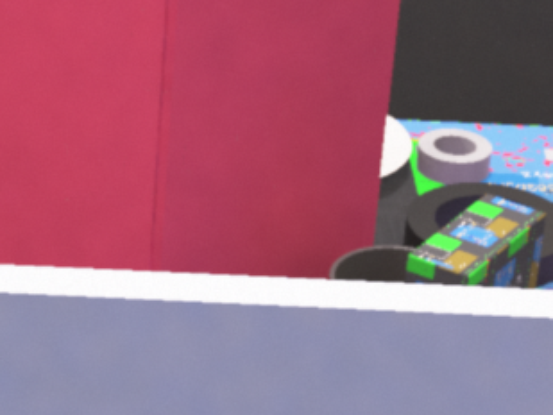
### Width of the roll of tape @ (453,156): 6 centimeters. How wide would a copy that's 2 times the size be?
12 centimeters

